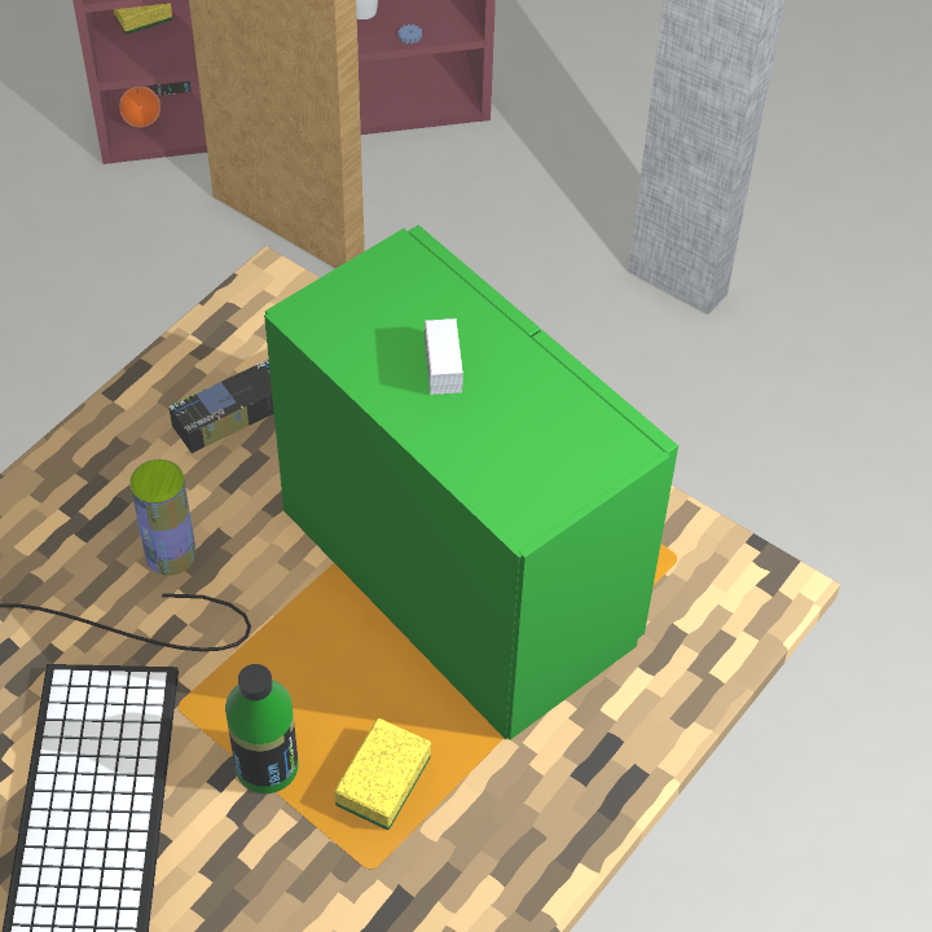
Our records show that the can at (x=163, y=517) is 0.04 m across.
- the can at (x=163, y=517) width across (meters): 0.04
